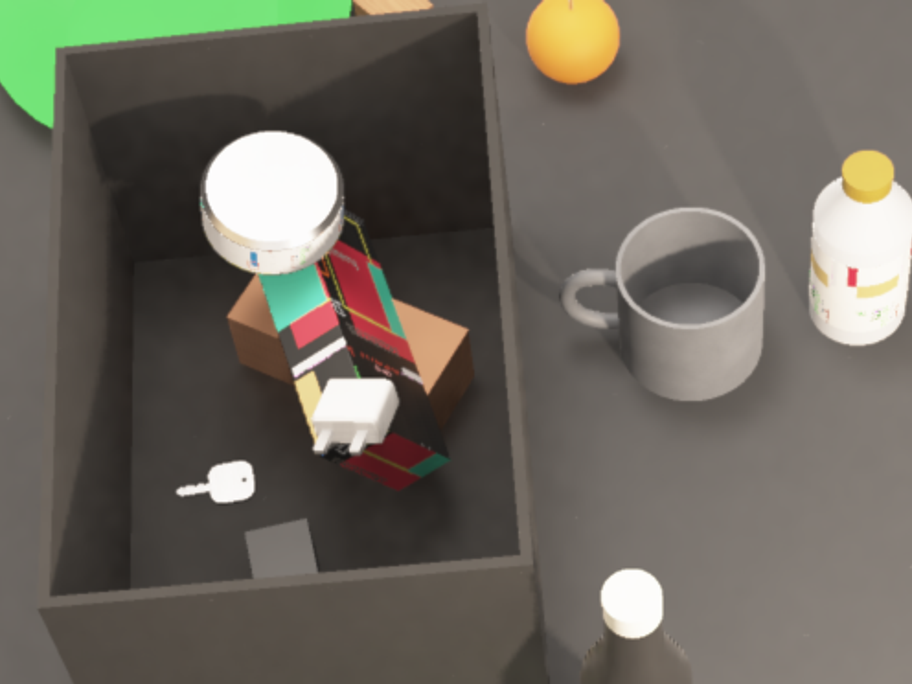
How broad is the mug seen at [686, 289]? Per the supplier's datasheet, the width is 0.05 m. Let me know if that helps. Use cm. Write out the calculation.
Actual size = 5.0 cm (your figure)
Answer: 5.0 cm
